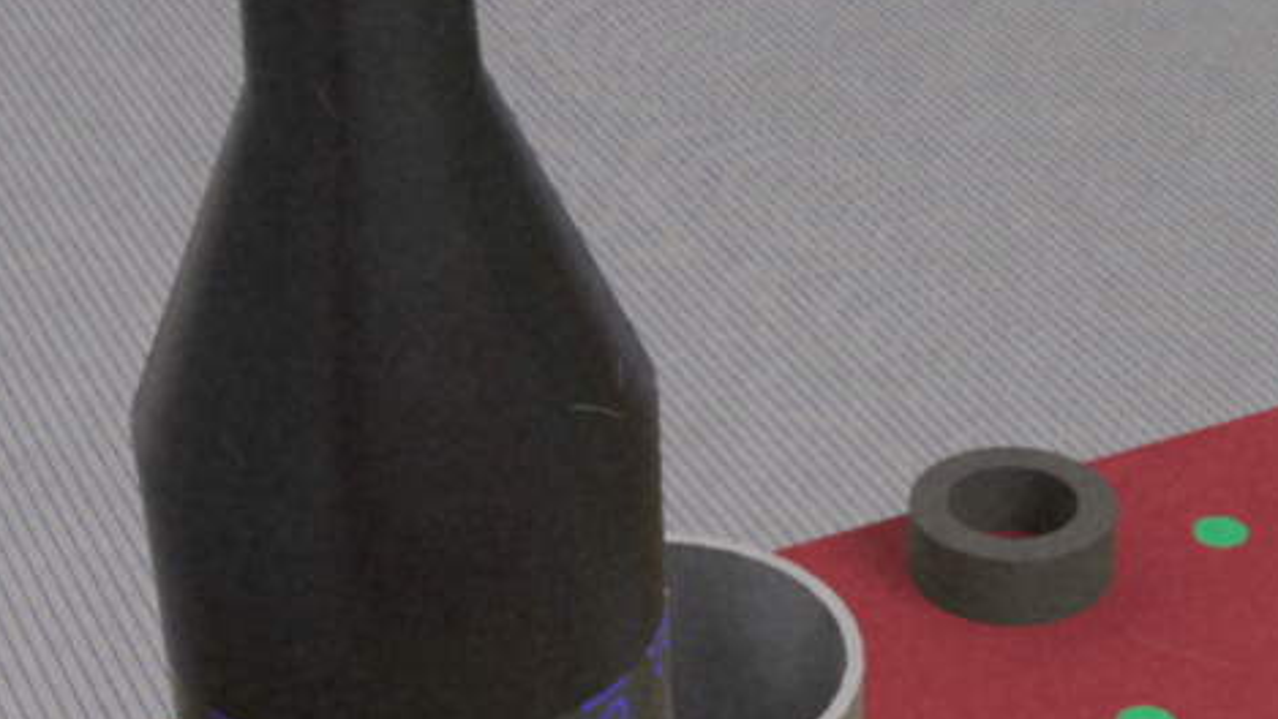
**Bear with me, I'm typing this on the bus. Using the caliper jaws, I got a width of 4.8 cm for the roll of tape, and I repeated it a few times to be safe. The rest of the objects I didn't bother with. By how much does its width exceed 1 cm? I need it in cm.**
3.8 cm

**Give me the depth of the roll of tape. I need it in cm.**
72.5 cm

